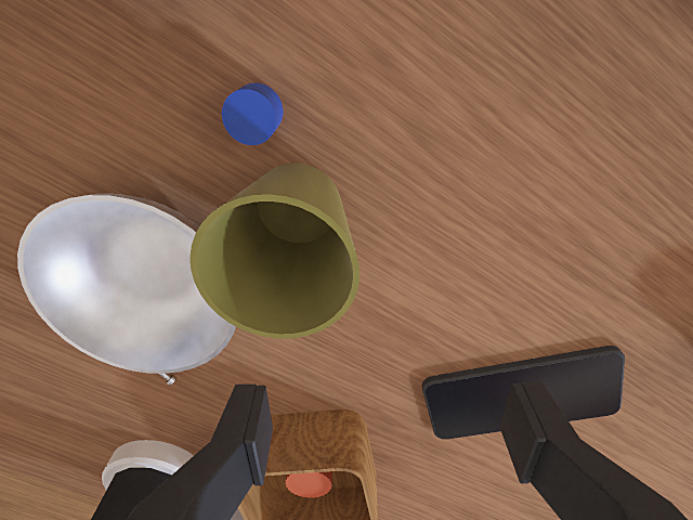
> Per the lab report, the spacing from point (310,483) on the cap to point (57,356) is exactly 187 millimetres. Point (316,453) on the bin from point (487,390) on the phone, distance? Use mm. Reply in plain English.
113 millimetres
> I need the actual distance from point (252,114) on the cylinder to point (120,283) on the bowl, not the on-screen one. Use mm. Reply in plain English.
It comes to 129 millimetres.
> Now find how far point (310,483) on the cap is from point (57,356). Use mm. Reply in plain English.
Straight line: 187 millimetres.
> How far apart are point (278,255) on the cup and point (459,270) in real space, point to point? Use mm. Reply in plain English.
Straight line: 96 millimetres.
